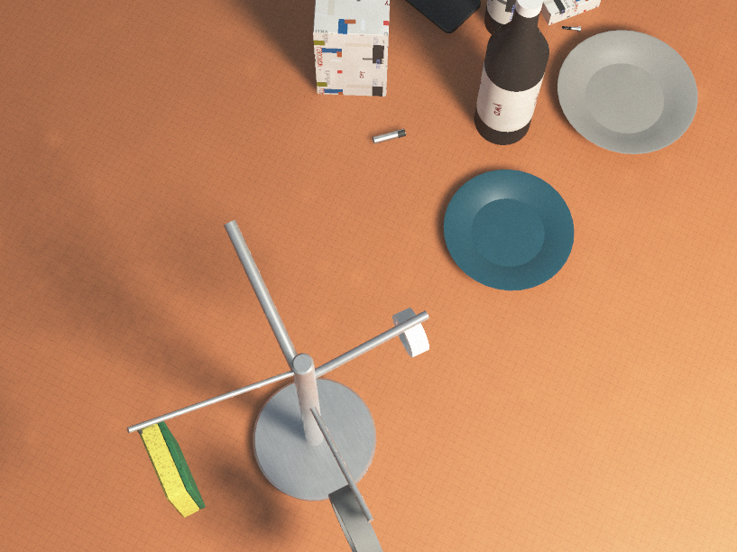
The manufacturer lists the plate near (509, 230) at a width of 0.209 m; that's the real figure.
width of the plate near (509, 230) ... 0.209 m
